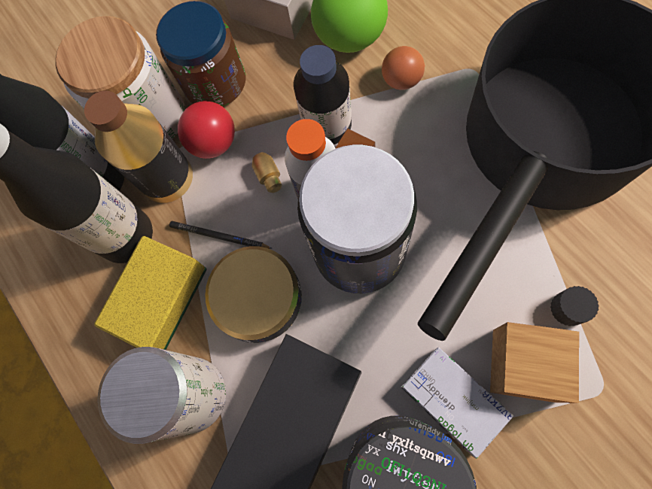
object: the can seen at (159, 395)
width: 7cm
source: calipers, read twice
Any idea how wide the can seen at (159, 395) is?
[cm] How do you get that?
True size ≈ 7.0 cm (given)
Answer: 7.0 cm
